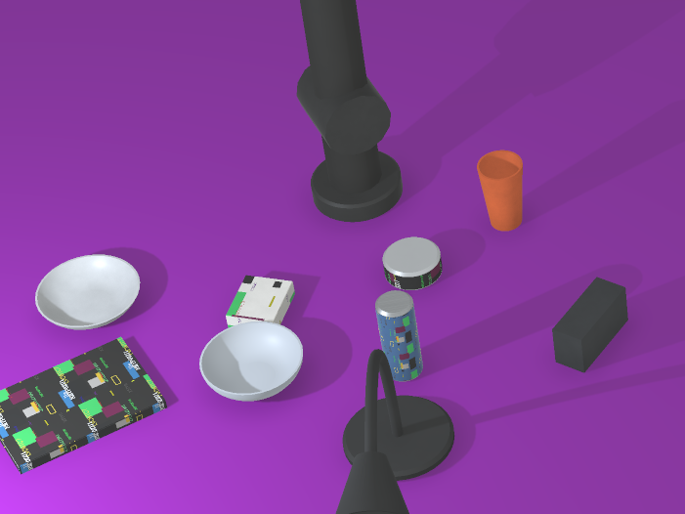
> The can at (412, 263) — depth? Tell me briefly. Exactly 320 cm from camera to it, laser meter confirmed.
320 cm, going by the figure you gave.
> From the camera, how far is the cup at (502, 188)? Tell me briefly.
It's 321 cm away.
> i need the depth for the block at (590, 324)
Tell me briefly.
305 cm.
